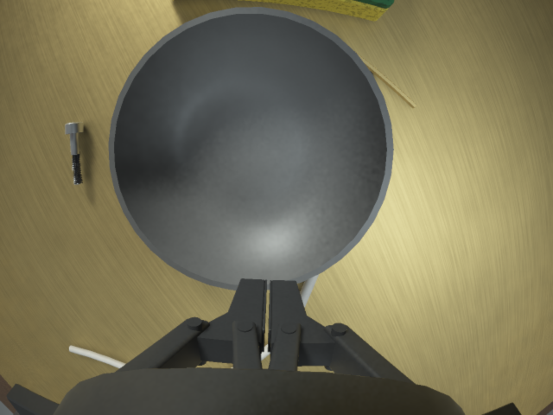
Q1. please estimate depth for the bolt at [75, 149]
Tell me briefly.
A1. Roughly 12.7 centimeters from the viewpoint.

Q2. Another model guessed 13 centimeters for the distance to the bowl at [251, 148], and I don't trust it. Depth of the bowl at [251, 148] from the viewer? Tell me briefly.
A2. Around 13.2 centimeters.

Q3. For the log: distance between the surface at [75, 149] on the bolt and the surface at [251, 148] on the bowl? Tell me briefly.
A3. Approximately 9.9 centimeters.

